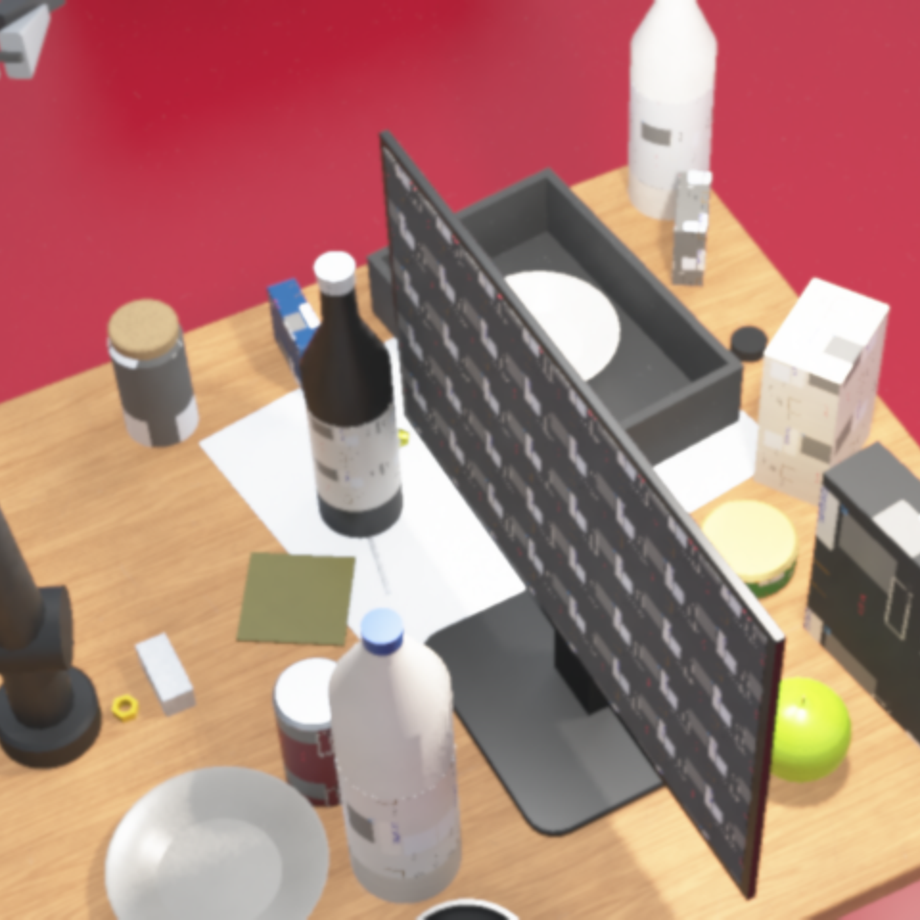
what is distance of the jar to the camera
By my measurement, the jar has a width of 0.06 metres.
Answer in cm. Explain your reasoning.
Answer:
Actual size: about 6.0 cm (your figure)
Endpoints: (117, 381), (188, 366)
Apparent size = sqrt((188 - 117)^2 + (381 - 366)^2) = 73 px
Focal length: about 2420 px
Distance = focal length * actual size / apparent size = 2420 * 6.0 / 73 = 198.9 cm
